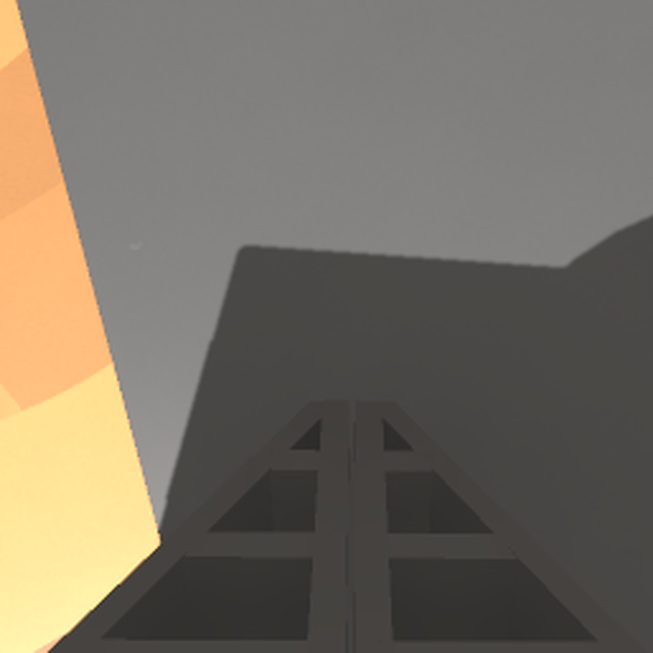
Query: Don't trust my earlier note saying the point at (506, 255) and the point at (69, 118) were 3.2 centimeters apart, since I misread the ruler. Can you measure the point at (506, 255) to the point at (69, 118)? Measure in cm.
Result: I'd say 6.7 centimeters.
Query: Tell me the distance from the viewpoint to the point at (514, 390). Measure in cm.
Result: It's 12.6 centimeters away.
